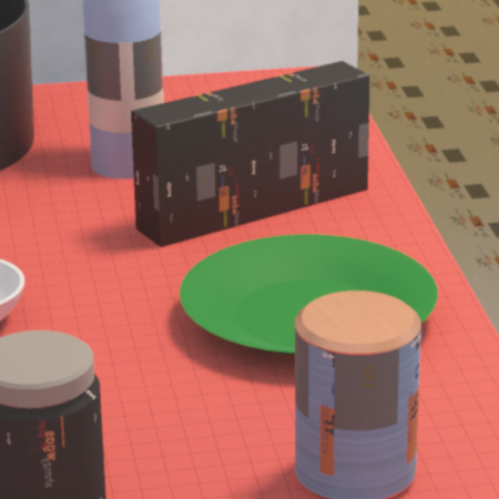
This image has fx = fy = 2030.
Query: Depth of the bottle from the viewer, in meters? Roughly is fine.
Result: Approximately 1.6 metres.
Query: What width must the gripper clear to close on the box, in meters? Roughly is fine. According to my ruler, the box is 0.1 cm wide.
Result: About 0.1 metres, going by the photo. Is 0.1 cm a typo?
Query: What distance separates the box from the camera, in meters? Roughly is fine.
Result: Approximately 1.5 metres.
